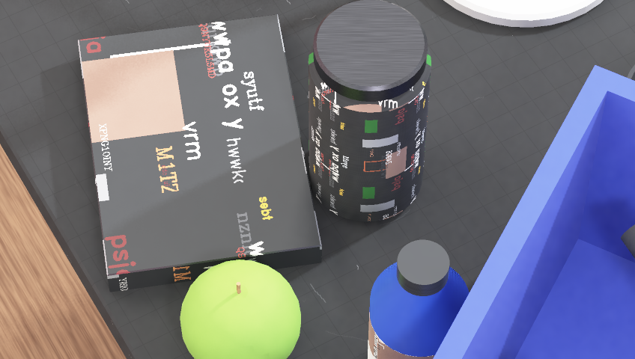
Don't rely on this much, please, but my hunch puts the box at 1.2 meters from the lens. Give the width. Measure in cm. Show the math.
Distance from the camera ~ 139.8 cm
Endpoints: (94, 166), (300, 137)
Size in the image = sqrt((300 - 94)**2 + (166 - 137)**2) = 208 px
Focal length ~ 2120 px
True size = distance from the camera * size in the image / focal length = 139.8 * 208 / 2120 = 13.7 cm
